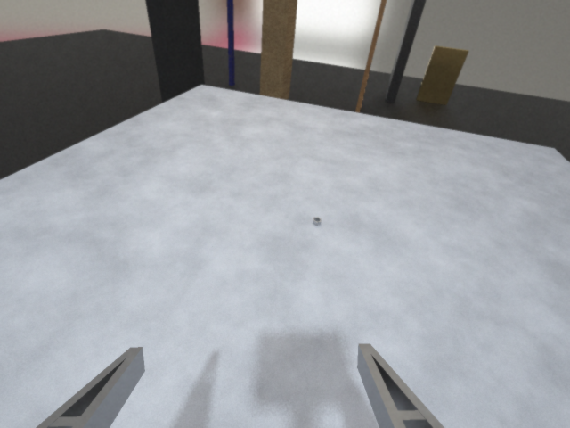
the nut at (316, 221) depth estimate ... 34.6 cm
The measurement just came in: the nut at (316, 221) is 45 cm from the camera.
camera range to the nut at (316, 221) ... 45 cm
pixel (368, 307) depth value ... 34.4 cm
